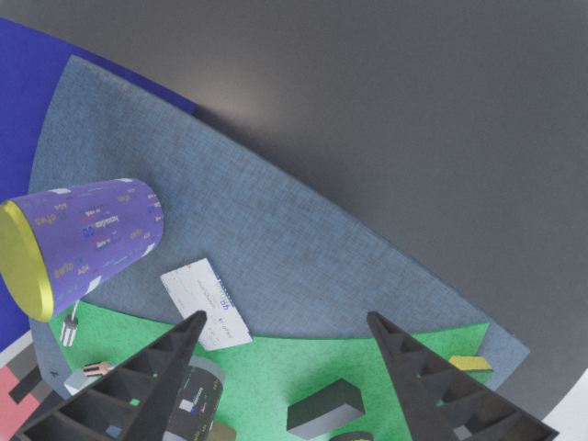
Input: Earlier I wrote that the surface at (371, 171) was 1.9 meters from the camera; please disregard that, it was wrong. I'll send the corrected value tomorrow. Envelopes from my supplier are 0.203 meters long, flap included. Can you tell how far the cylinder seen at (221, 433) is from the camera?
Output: 0.225 meters.
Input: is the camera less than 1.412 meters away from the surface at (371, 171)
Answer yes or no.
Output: Yes.
